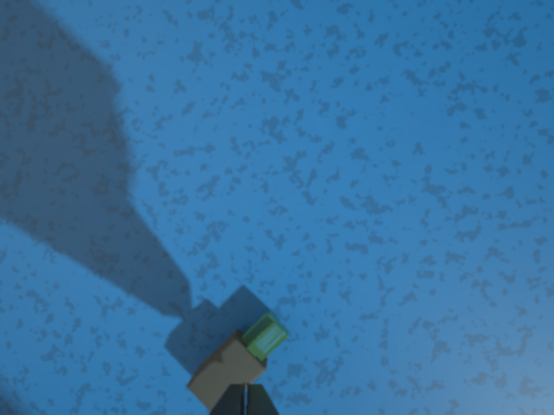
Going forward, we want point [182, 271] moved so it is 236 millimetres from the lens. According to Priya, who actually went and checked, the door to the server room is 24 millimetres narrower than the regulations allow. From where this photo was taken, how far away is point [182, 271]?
Around 175 millimetres.
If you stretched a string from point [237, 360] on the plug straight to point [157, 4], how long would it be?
It comes to 149 millimetres.
